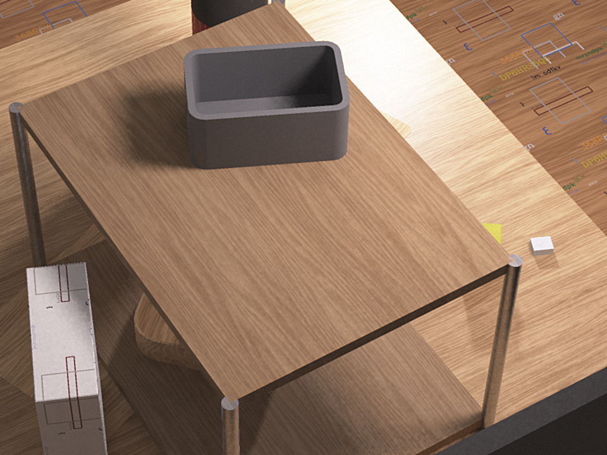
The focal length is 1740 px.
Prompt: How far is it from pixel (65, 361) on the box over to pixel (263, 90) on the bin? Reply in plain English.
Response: The distance from pixel (65, 361) on the box to pixel (263, 90) on the bin is 0.34 m.

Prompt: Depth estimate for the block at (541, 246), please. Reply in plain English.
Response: The block at (541, 246) sits 1.94 m from the camera.

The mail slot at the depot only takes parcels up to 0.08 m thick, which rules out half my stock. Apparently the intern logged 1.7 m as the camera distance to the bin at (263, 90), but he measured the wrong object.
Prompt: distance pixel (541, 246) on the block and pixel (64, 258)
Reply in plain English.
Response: Between pixel (541, 246) on the block and pixel (64, 258), the distance is 0.53 m.

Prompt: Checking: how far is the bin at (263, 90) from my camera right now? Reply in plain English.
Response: The distance between the lens and the bin at (263, 90) is 1.71 m.

